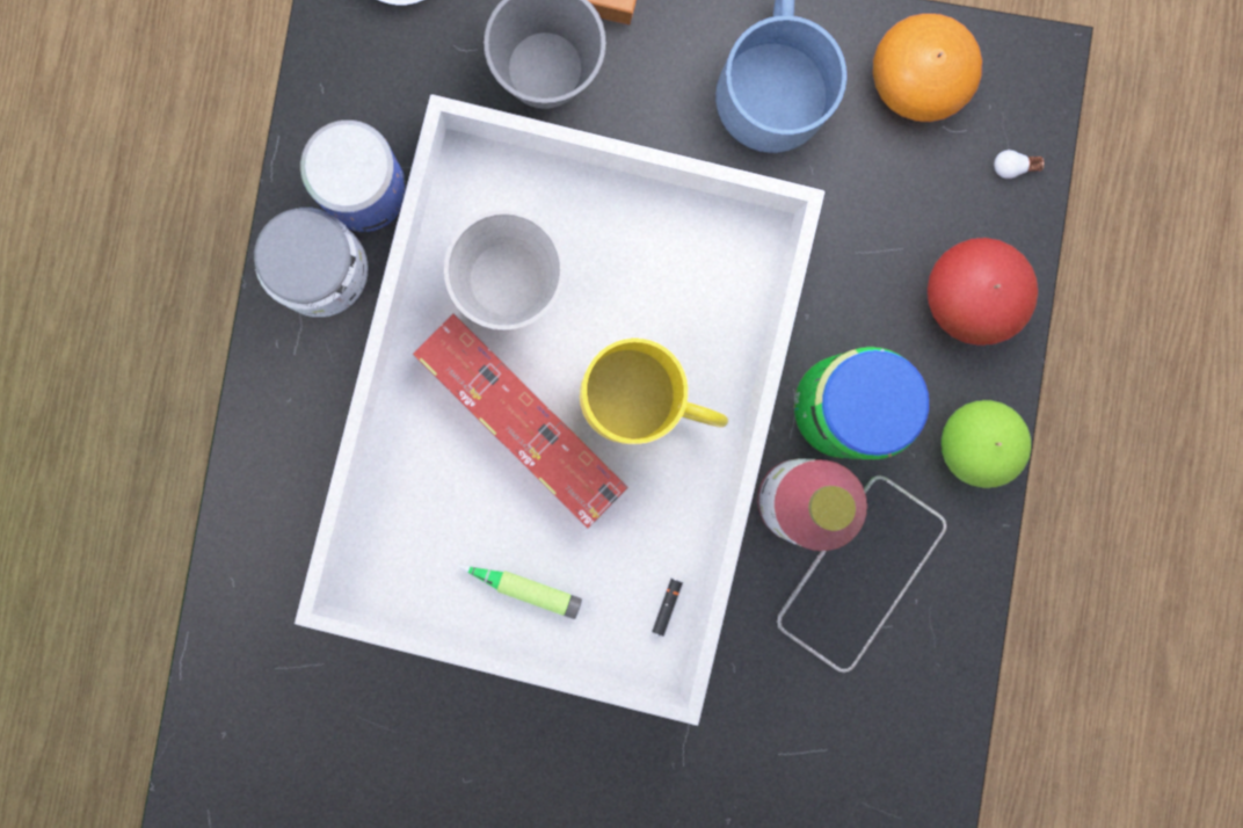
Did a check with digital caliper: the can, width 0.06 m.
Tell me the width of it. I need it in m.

0.06m

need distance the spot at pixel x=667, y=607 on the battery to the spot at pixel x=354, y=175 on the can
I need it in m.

about 0.376m

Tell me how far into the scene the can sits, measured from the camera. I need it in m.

about 1.125m

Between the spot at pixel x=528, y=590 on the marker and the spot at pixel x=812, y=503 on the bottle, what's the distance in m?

about 0.233m

